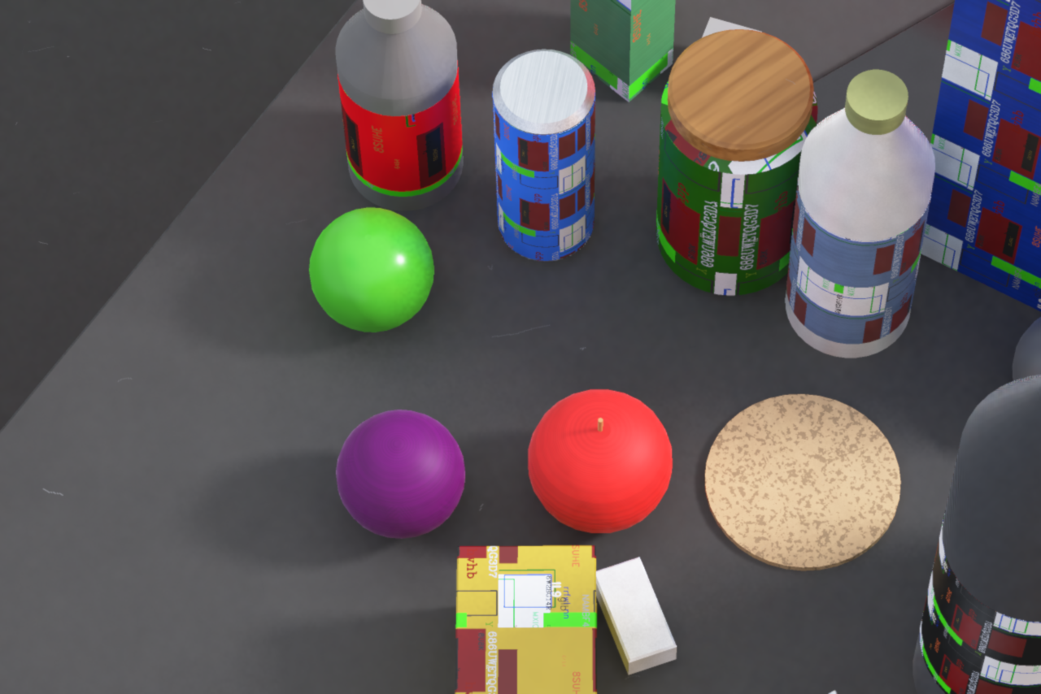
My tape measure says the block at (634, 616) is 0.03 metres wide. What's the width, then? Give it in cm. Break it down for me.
Real span ≈ 3.0 cm (as stated)
There's nothing to calculate: the width is 3.0 cm.
